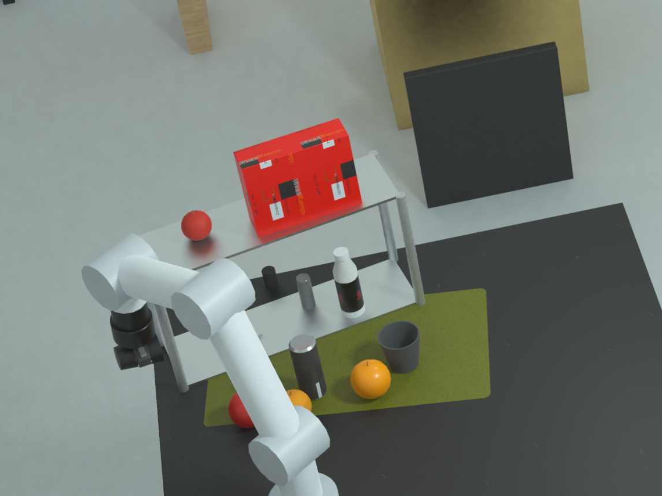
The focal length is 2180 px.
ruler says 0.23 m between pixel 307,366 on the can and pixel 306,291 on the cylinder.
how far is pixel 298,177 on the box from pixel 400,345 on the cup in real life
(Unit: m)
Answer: I get 0.35 m.
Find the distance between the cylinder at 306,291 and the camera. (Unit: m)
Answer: Depth: 3.77 m.
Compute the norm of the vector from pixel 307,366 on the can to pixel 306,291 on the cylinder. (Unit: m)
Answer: It comes to 0.23 m.
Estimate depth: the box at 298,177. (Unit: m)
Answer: It's 3.55 m away.
